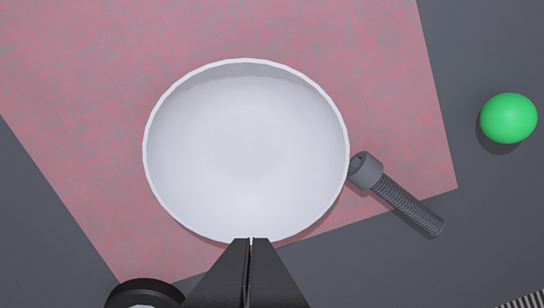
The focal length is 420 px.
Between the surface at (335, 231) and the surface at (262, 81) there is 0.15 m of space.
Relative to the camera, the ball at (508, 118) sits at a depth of 0.29 m.
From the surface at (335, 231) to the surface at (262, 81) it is 0.15 m.
